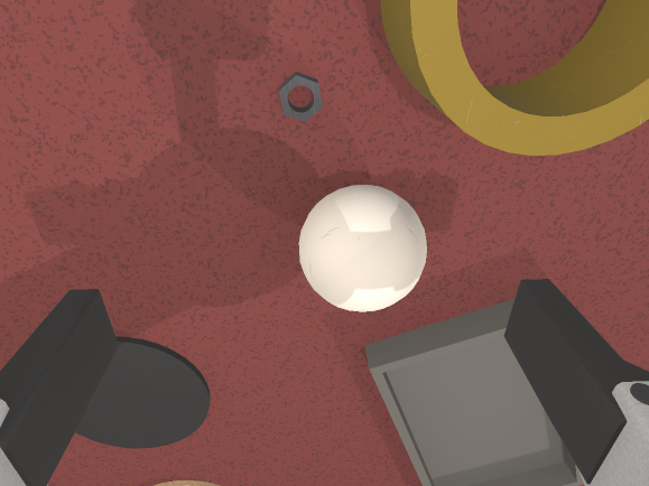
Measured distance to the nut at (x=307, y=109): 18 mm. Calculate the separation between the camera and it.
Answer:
It looks closer to 17.7 centimetres, so I'd double-check that 18 mm.
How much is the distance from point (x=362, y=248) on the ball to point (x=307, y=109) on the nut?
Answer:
6.2 centimetres.
